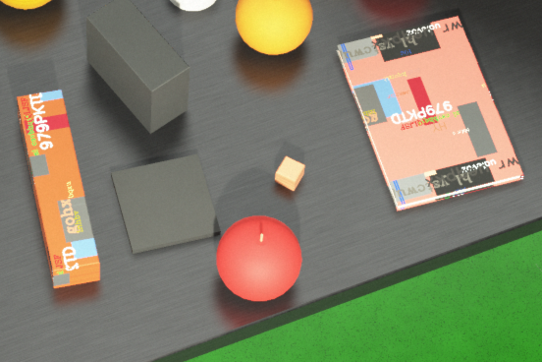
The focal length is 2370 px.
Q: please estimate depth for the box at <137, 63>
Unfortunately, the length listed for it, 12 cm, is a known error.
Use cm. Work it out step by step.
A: Real span ~ 12.7 cm
Edges: (94, 13), (181, 113)
Span in the image = sqrt((181 - 94)**2 + (113 - 13)**2) = 133 px
Depth = focal length * real span / span in the image = 2370 * 12.7 / 133 = 226.3 cm
